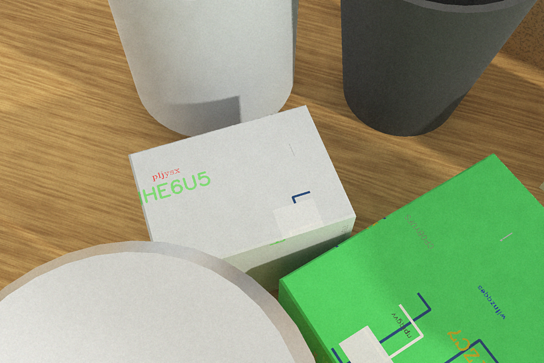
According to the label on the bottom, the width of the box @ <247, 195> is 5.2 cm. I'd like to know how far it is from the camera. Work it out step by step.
Physical size ≈ 5.2 cm (given)
Endpoints: (149, 236), (341, 183)
Apparent size = √((341 − 149)² + (236 − 183)²) = 199 px
Focal length ≈ 590 px
Depth = focal length × physical size / apparent size = 590 × 5.2 / 199 = 15.4 cm
